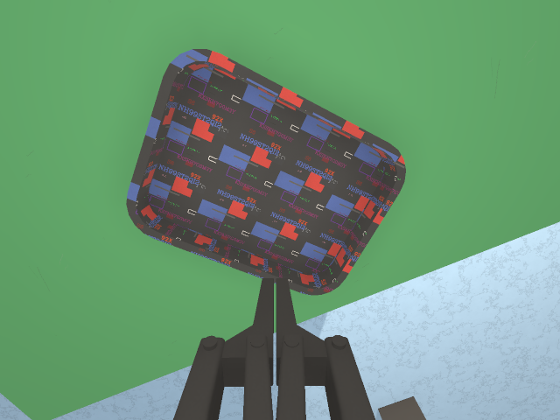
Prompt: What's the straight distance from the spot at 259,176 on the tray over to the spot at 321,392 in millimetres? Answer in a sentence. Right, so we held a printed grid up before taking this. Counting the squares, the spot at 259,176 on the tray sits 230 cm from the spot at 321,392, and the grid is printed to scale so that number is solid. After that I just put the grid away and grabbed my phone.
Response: The segment joining the spot at 259,176 on the tray and the spot at 321,392 has a length of 2300 millimetres.

